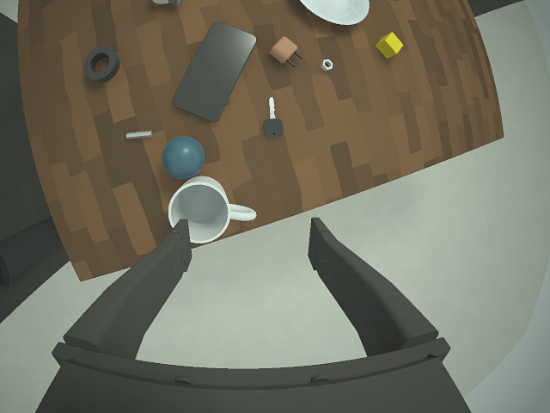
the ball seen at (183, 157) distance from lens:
11.3 inches.
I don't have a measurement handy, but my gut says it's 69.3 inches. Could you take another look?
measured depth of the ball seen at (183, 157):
11.3 inches.
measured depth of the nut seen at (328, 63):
14.1 inches.
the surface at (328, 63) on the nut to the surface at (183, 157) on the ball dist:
10.6 inches.
